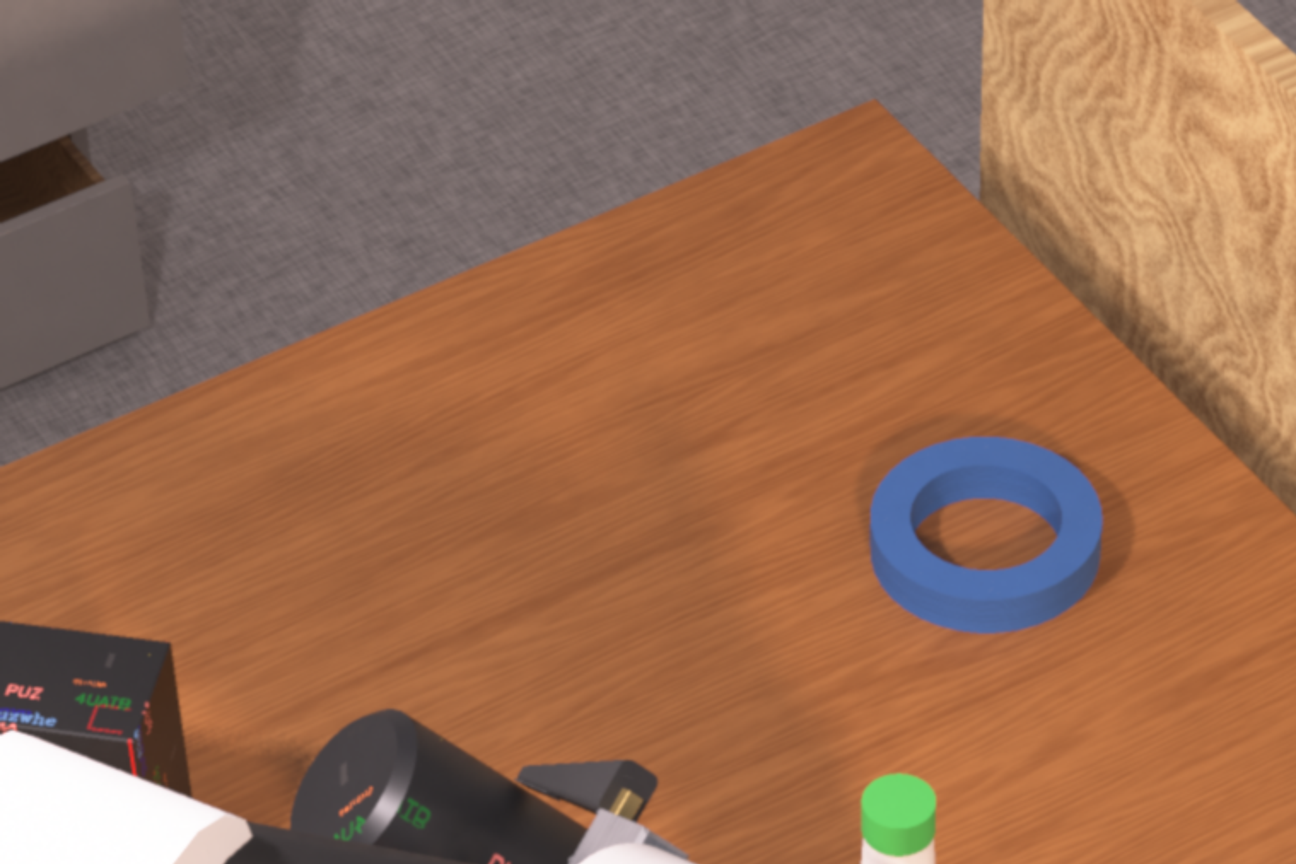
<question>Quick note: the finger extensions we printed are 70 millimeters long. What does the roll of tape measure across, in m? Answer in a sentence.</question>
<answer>The span of the roll of tape from edge to edge is 0.11m.</answer>
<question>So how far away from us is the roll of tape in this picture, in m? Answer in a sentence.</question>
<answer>The roll of tape has a depth from the camera of 2.6m.</answer>
